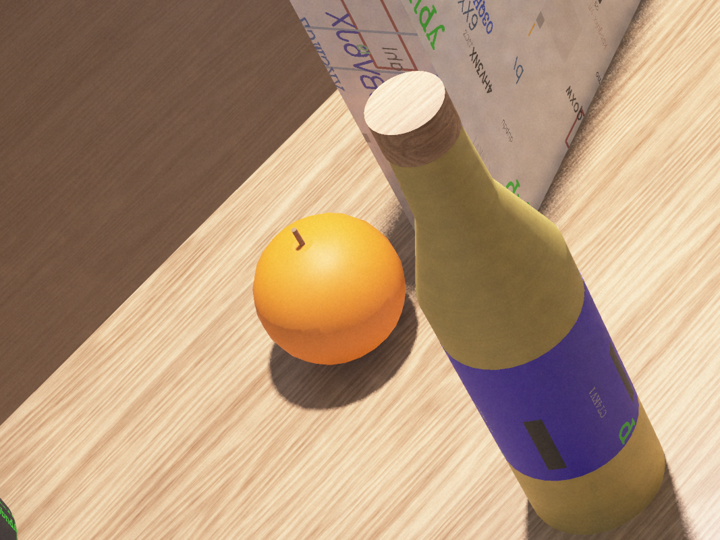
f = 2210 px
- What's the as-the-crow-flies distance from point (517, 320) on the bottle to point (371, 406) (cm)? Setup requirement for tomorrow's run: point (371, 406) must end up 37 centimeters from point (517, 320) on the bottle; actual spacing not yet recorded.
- around 20 centimeters
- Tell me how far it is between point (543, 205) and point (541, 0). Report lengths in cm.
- around 9.6 centimeters
